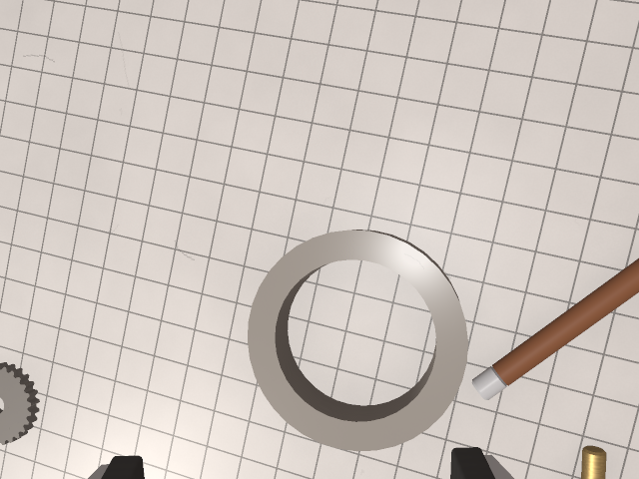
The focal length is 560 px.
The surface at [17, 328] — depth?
325 mm

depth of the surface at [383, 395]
283 mm

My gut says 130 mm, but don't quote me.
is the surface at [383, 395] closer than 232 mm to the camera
no

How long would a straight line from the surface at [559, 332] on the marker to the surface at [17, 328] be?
293 mm

